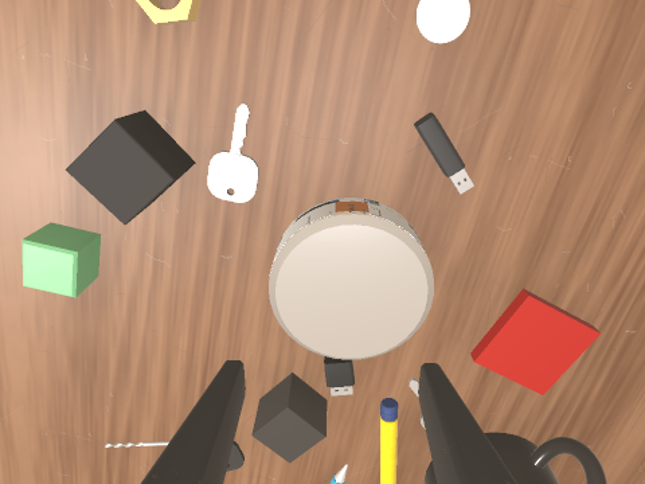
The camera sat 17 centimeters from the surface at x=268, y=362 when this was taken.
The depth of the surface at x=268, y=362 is 17 centimeters.
